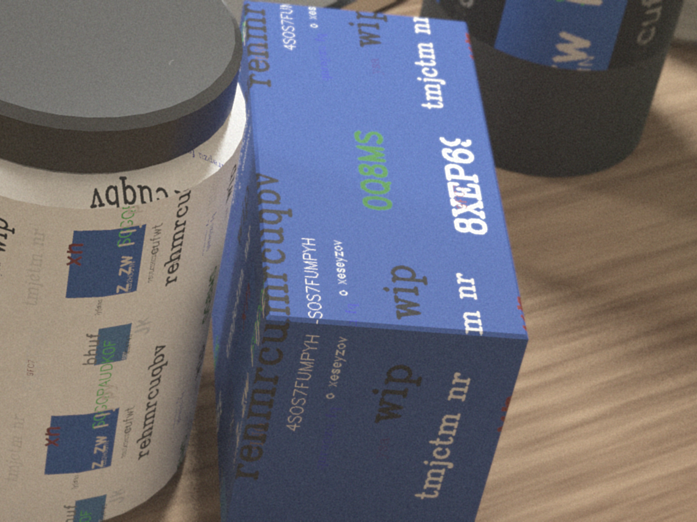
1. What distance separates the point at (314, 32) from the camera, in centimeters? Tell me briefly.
Measured from the camera, the point at (314, 32) is 59.3 centimetres away.
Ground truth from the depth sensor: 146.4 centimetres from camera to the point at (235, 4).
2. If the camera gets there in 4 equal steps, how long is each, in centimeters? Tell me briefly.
It works out to 36.6 centimetres.
